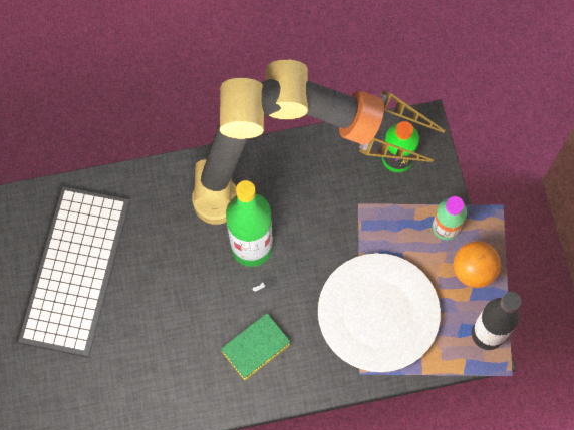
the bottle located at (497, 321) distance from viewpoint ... 1.87 m
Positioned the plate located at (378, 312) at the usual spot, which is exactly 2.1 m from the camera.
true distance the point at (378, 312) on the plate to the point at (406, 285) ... 0.07 m
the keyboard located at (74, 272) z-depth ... 2.11 m
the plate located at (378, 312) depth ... 2.1 m
